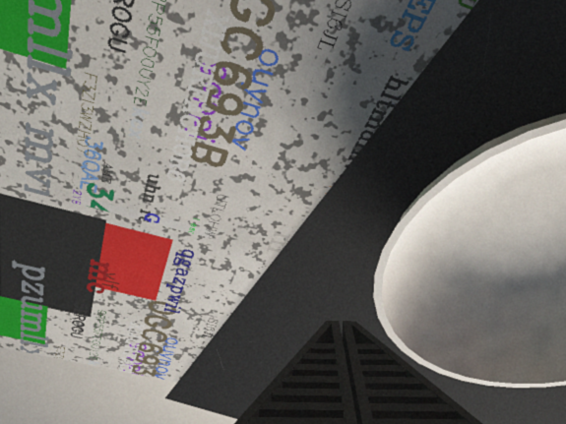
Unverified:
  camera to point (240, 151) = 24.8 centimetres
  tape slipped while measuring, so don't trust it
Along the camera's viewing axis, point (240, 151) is 19.7 centimetres out.
